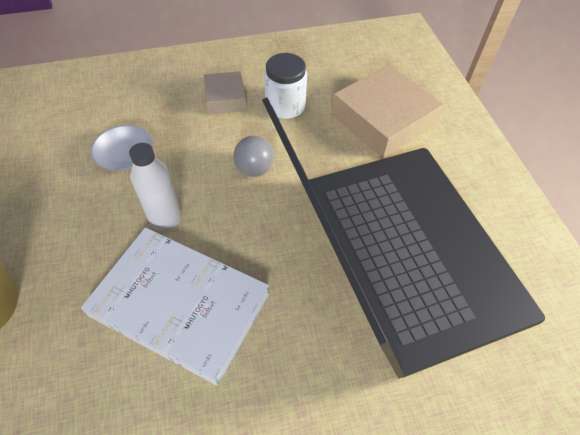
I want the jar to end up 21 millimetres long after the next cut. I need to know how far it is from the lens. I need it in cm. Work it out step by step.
Real size ≈ 11.0 cm
Endpoints: (285, 52), (285, 118)
Size in pixels = 118 − 52 = 66 px
Focal length ≈ 460 px
Distance = focal length × real size / size in pixels = 460 × 11.0 / 66 = 76.7 cm
